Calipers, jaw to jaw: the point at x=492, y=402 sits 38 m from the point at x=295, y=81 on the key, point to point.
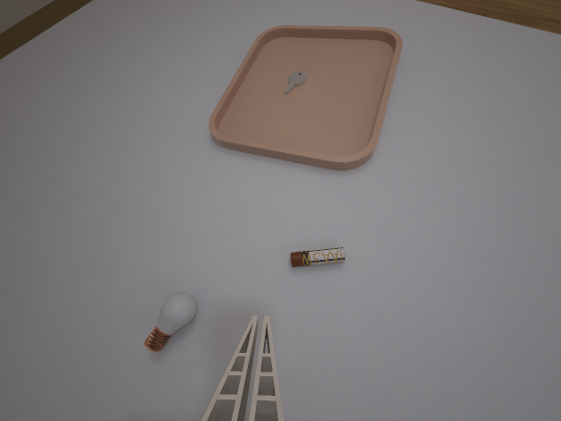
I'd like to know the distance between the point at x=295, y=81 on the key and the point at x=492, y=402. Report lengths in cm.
38 m can't be right. It looks like about 38.1 centimeters.
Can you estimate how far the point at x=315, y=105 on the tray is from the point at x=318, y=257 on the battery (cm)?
20.5 centimeters.
